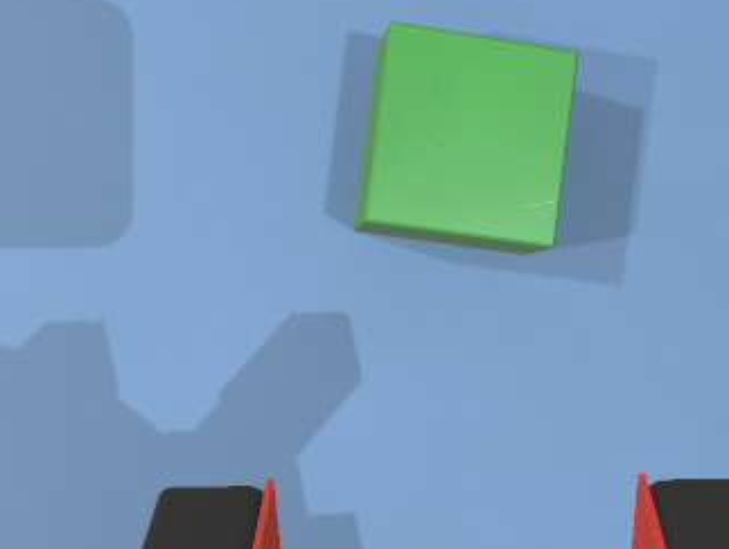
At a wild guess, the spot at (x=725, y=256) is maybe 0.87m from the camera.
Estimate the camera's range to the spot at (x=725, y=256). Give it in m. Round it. 0.21m, roughly.
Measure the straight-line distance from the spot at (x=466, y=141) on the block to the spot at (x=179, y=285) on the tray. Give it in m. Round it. roughly 0.05m
